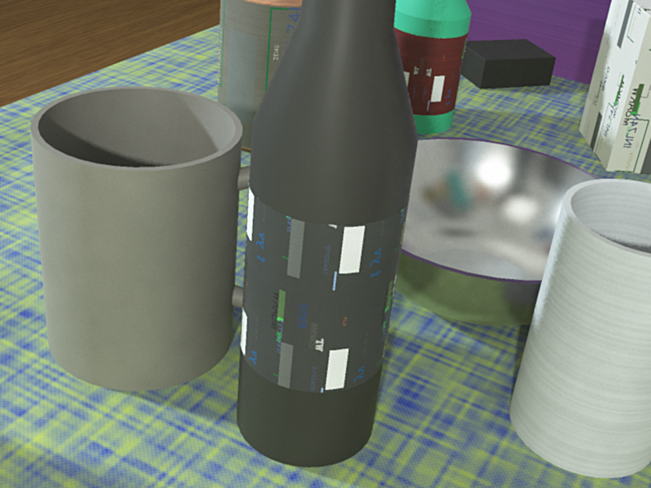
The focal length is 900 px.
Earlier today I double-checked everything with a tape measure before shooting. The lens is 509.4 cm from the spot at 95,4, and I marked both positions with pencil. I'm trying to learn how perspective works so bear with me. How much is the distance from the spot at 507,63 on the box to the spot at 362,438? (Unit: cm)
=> 62.8 cm
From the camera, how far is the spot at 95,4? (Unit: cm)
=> 509.4 cm
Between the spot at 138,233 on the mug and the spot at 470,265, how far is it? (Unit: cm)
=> 28.9 cm
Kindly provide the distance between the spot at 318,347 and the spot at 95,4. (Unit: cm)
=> 503.3 cm
